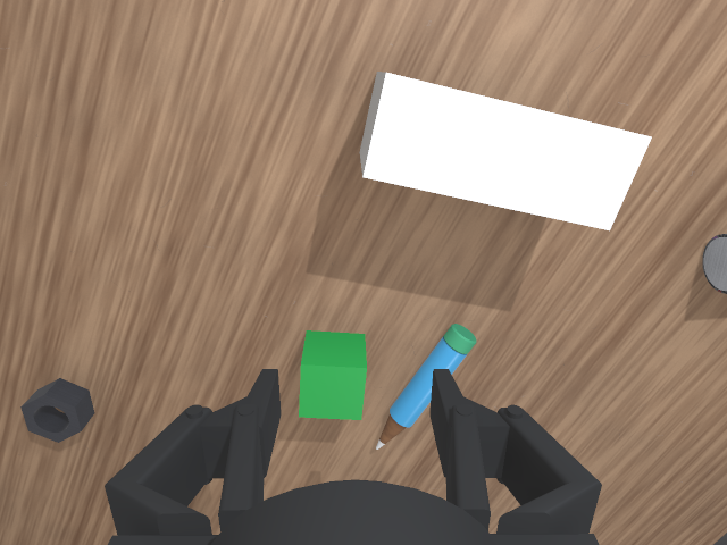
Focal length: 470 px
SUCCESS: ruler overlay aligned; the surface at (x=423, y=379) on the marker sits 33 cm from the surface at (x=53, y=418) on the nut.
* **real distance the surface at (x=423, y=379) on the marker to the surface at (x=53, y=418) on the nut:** 33 cm
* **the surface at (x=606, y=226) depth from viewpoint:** 27.7 cm
